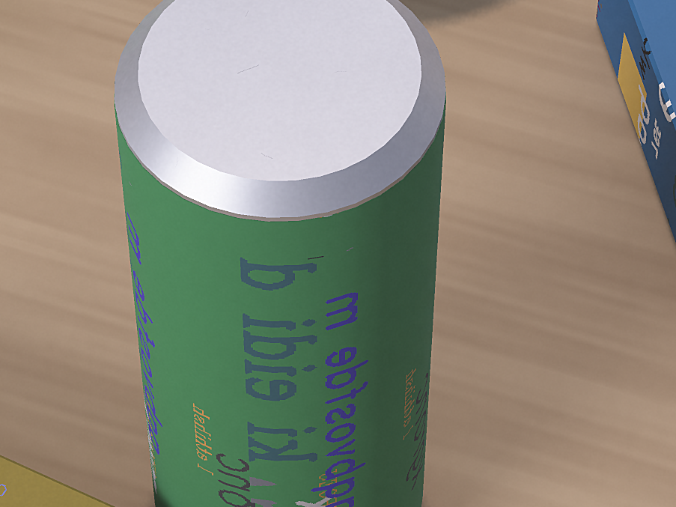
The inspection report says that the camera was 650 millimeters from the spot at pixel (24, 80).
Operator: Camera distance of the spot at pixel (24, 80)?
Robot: 650 millimeters.
